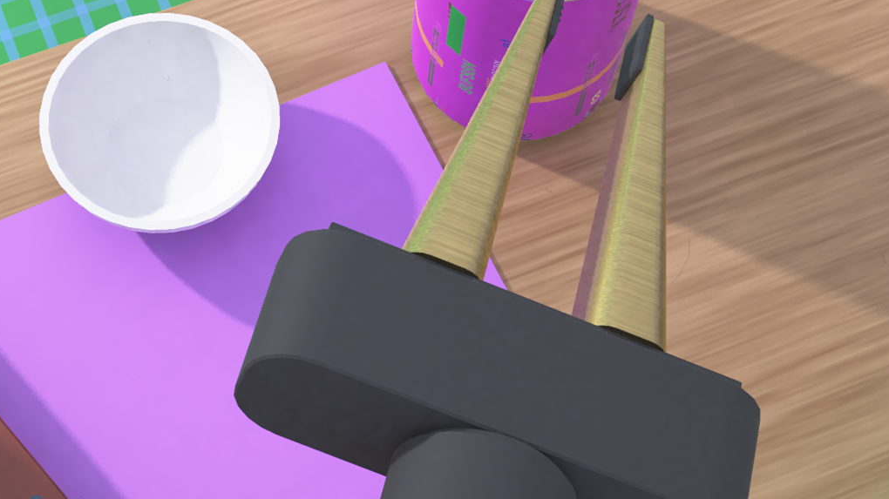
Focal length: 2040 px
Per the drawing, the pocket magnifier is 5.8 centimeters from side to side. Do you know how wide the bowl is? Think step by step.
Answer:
Distance ≈ 68.6 cm
Endpoints: (78, 203), (241, 40)
Size in the image = √((241 − 78)² + (203 − 40)²) = 231 px
Actual size = distance × size in the image / focal length = 68.6 × 231 / 2040 = 7.8 cm
